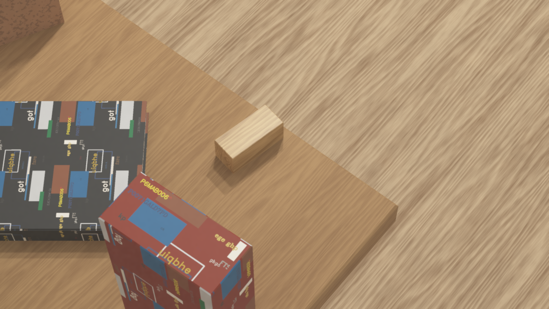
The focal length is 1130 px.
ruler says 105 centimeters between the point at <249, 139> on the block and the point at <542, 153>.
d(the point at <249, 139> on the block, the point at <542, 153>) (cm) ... 105
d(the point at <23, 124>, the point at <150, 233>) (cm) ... 27
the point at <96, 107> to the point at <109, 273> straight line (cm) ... 14
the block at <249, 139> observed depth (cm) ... 90
